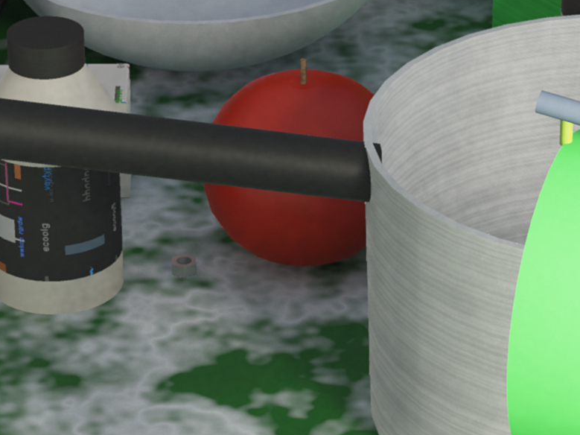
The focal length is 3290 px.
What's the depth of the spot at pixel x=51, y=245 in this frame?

1.29 m

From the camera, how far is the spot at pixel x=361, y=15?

1.55 m

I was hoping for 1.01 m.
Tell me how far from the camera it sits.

1.55 m

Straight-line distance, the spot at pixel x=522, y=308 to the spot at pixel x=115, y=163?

0.31 m

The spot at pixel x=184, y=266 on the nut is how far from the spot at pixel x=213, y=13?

0.24 m

